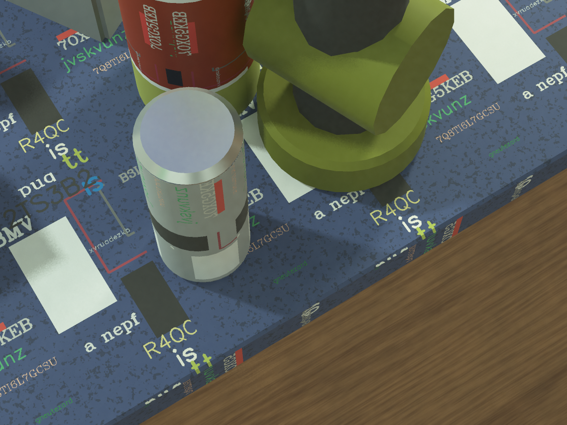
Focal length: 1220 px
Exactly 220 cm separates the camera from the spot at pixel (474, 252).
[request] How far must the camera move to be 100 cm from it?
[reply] 120 cm
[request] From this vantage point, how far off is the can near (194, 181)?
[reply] ~73.1 cm
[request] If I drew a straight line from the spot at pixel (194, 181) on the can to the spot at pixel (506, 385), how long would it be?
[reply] ~146.7 cm
